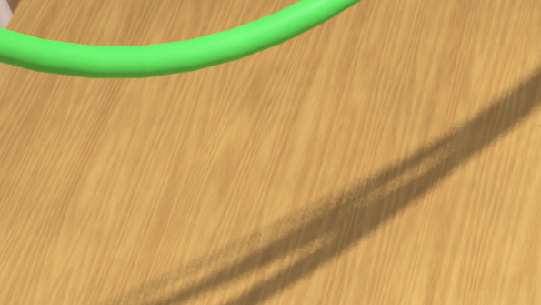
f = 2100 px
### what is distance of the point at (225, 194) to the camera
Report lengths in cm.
110.9 centimeters

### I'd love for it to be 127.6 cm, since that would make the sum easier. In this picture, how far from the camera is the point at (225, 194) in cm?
110.9 centimeters

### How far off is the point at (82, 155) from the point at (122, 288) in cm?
13 centimeters

